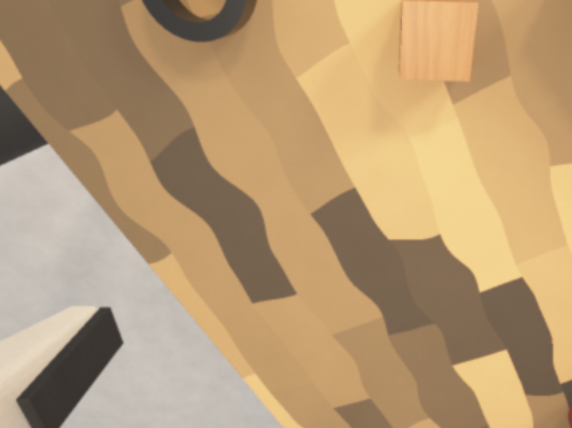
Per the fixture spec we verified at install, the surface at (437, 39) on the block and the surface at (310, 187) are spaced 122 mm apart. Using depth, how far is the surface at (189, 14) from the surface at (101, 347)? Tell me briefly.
Straight line: 201 mm.
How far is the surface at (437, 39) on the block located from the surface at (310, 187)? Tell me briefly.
I get 122 mm.
